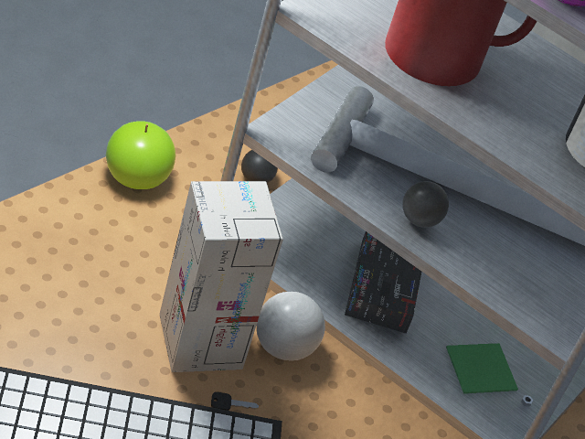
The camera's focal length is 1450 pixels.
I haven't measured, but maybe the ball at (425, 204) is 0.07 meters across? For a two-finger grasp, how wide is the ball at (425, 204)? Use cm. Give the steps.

Depth ~ 133.3 cm
Edge pixels: (409, 188), (441, 219)
Size in the image = sqrt((441 - 409)**2 + (219 - 188)**2) = 45 px
Actual size = depth * size in the image / focal length = 133.3 * 45 / 1450 = 4.1 cm
